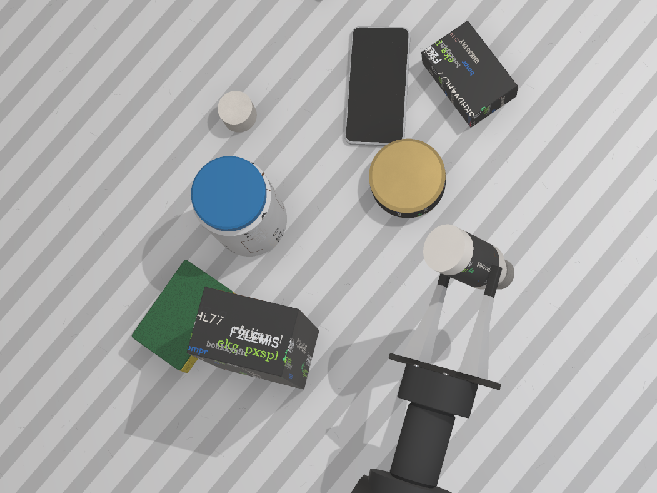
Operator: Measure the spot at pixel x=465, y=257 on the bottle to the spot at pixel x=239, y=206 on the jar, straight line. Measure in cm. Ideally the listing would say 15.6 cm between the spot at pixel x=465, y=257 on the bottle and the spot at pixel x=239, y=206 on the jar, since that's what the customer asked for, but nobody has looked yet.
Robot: 26.1
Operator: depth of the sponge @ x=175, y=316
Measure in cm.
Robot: 125.3
